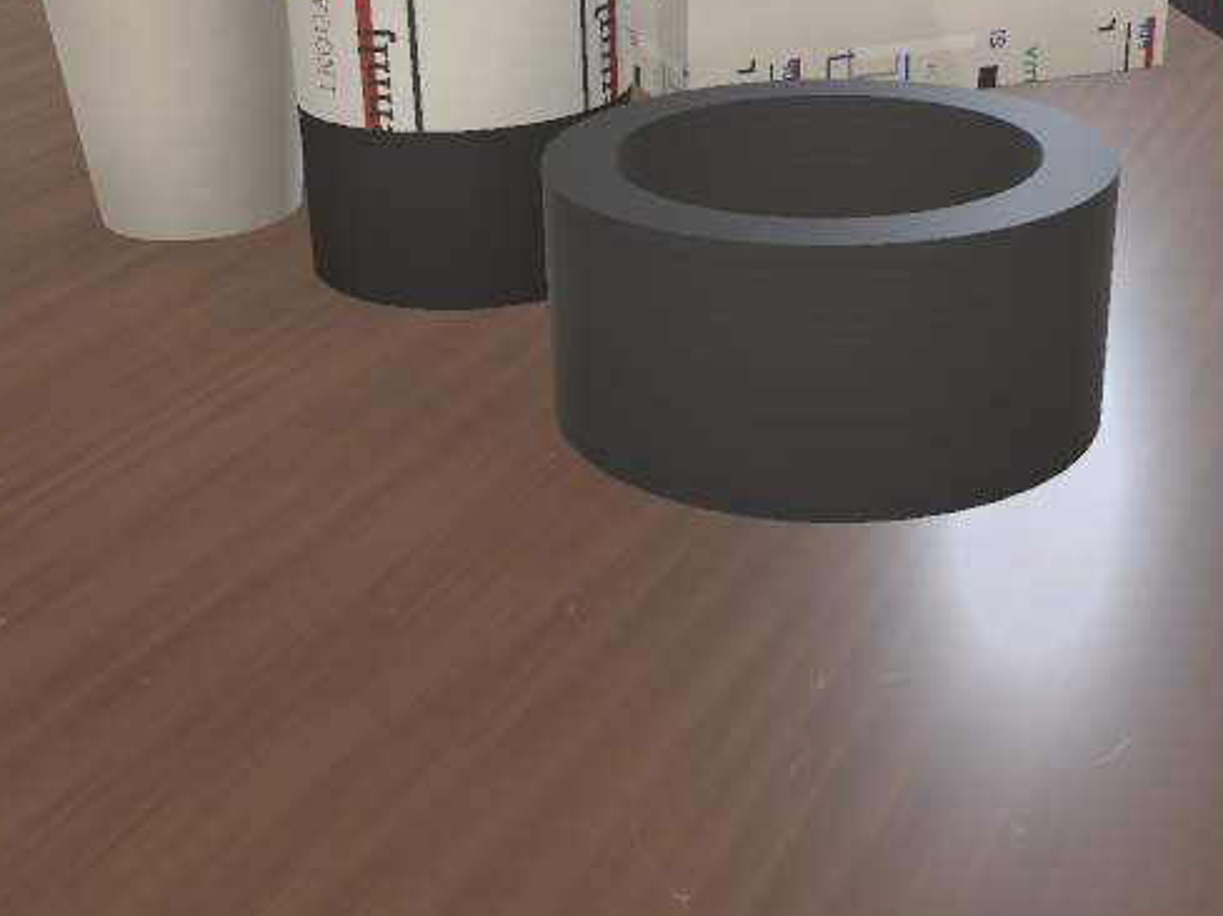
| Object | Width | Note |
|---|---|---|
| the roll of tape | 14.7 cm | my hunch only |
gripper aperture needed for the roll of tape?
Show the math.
Depth ≈ 31.0 cm
Opposite edges: (548, 300), (1109, 300)
Apparent size = 1109 - 548 = 561 px
Focal length ≈ 1810 px
True size = depth * apparent size / focal length = 31.0 * 561 / 1810 = 9.6 cm
